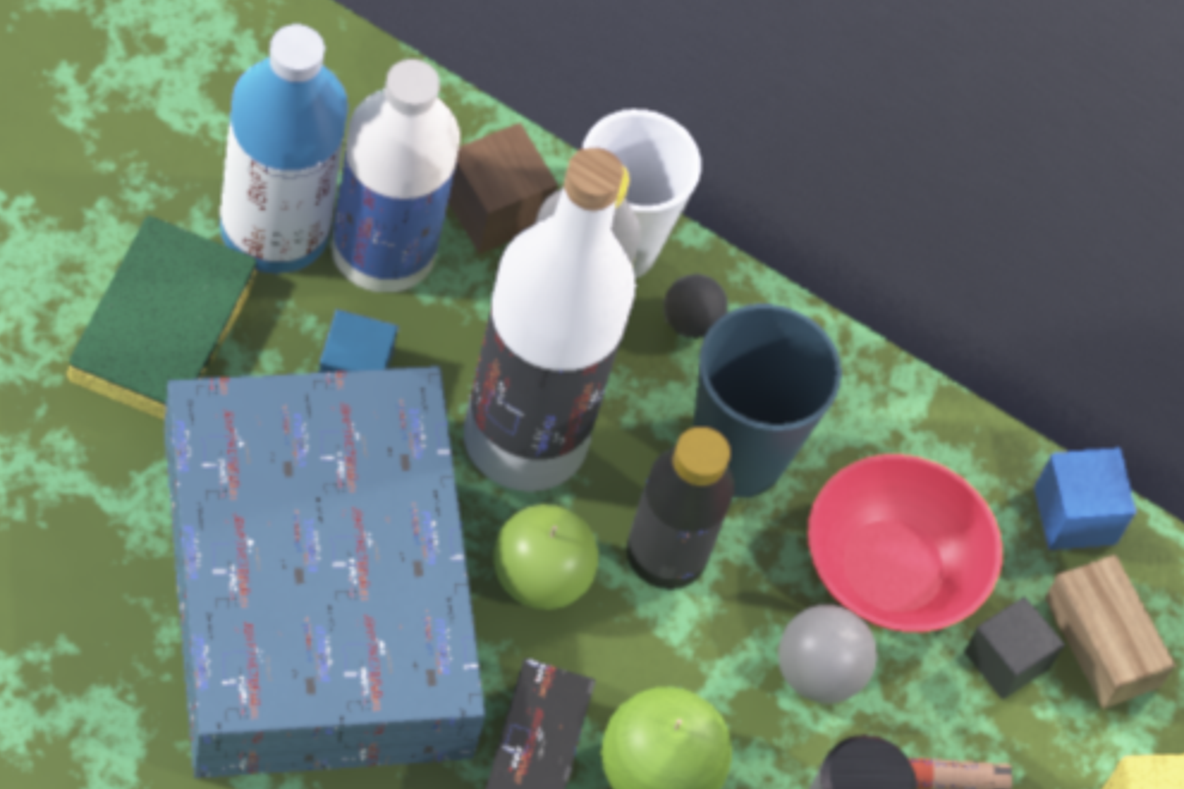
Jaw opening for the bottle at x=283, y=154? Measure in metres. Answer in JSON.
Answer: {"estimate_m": 0.07}
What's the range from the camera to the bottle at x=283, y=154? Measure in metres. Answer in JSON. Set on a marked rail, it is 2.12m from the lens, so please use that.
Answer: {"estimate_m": 2.12}
